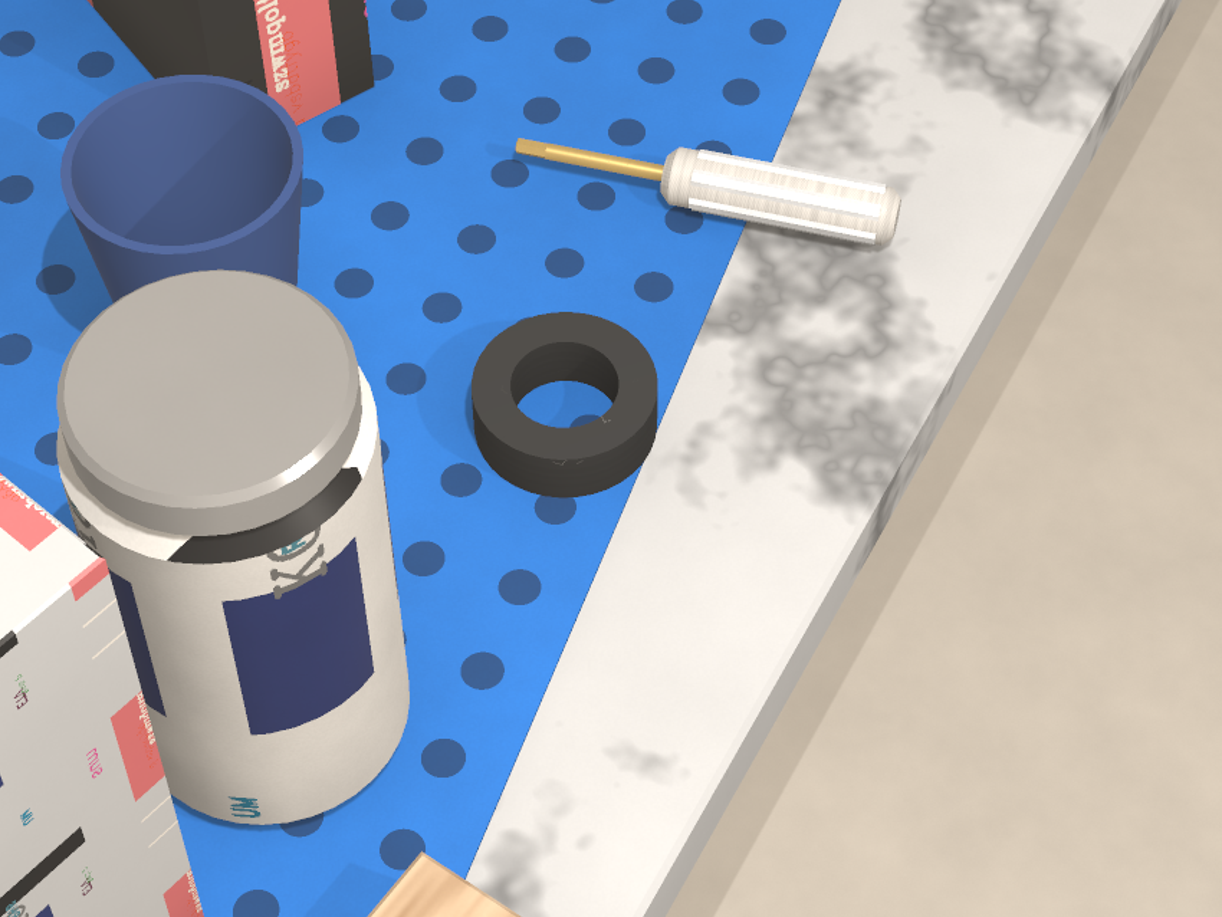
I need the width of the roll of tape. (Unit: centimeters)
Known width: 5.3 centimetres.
It's 5.3 centimetres.
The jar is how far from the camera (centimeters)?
60.2 centimetres from the camera.
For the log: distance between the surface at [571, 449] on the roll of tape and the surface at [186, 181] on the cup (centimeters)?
14.3 centimetres
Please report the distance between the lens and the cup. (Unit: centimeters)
It's 78.8 centimetres away.
